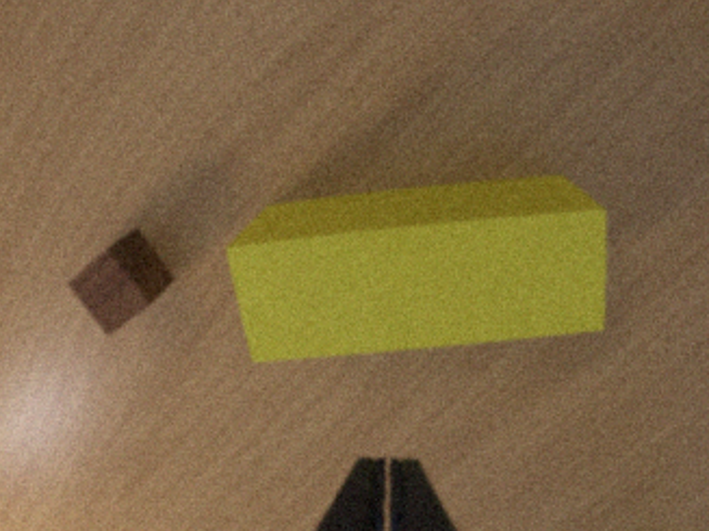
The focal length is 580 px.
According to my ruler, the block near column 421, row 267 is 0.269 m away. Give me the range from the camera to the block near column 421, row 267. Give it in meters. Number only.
0.269
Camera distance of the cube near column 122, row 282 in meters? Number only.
0.335
